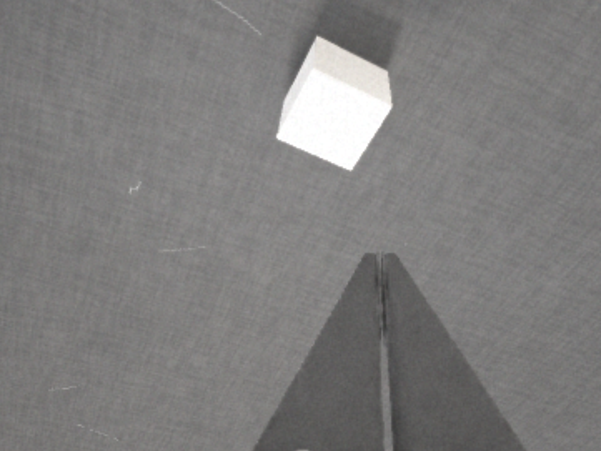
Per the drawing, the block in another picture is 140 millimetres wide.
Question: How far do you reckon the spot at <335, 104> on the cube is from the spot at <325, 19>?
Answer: About 35 millimetres, straight-line.

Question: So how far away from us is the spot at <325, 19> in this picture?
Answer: I'd estimate 197 millimetres.

